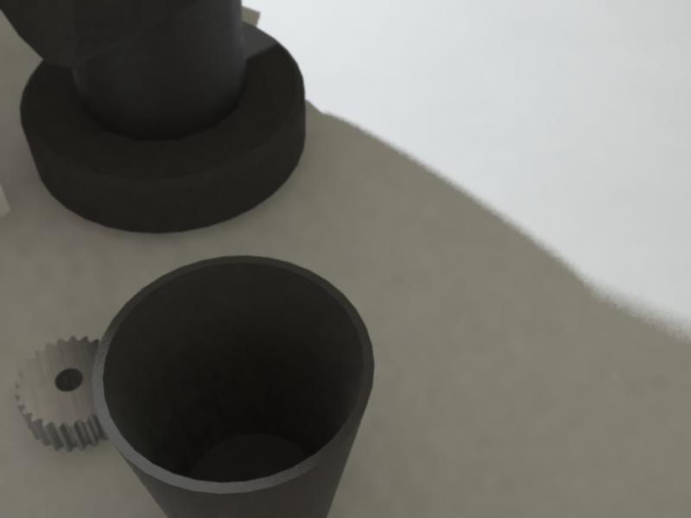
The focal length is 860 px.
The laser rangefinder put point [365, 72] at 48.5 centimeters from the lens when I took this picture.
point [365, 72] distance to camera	48.5 centimeters.
